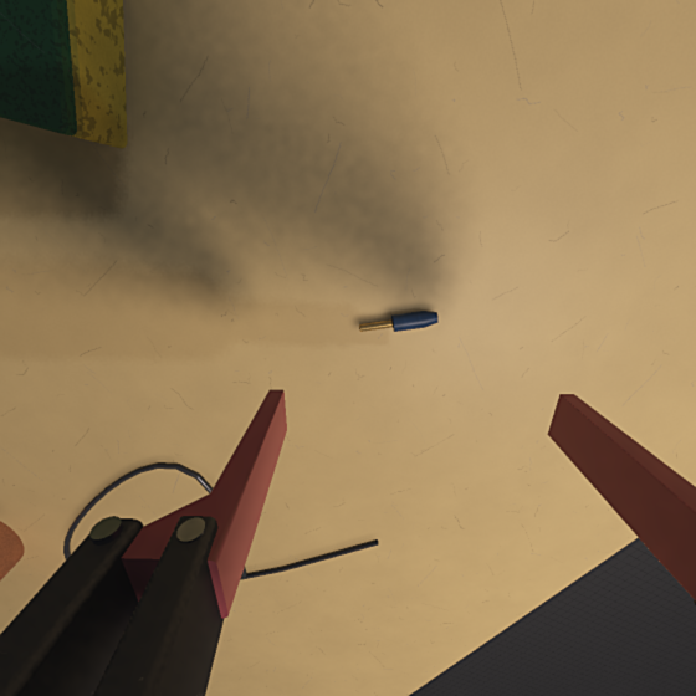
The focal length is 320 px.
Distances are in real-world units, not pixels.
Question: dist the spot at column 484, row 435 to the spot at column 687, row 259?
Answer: 0.138 m

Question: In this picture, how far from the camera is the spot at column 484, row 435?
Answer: 0.205 m

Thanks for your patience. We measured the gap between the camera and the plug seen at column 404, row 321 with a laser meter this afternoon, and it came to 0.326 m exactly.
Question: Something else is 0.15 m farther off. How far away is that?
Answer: 0.476 m

